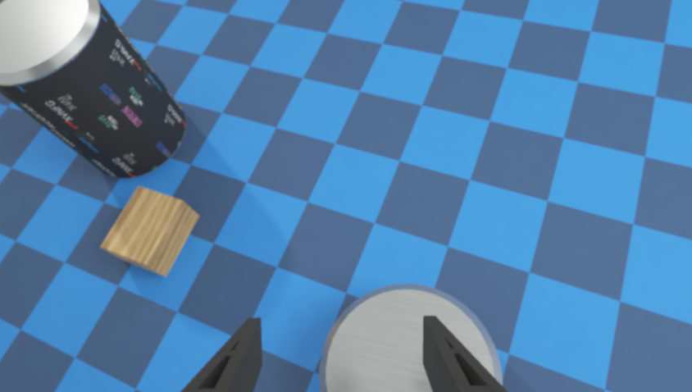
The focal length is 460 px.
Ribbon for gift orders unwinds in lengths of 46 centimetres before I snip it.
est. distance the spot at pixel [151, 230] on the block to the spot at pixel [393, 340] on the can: 16 centimetres
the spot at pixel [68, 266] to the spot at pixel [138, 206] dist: 7 centimetres
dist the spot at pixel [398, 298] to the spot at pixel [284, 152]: 14 centimetres
